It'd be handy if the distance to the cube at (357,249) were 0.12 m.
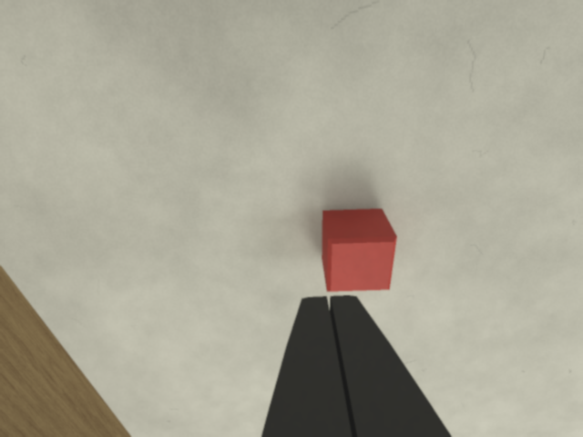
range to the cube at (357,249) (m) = 0.13
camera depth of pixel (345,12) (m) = 0.11
